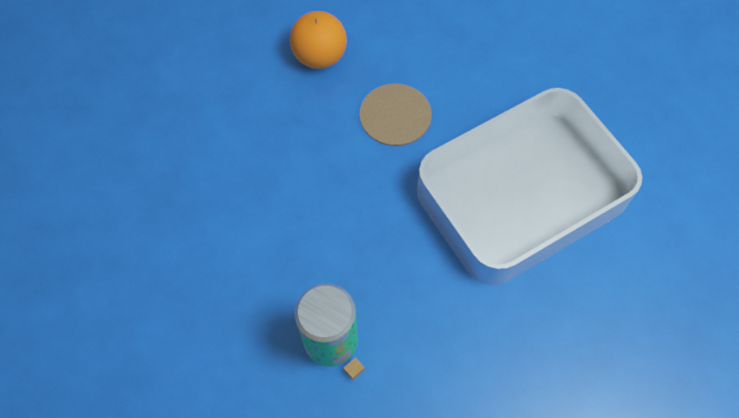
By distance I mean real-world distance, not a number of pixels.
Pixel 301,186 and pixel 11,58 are 48.9 cm apart.
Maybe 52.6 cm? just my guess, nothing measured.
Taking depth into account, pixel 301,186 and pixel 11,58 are 48.9 cm apart.
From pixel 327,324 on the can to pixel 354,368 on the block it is 11.5 cm.
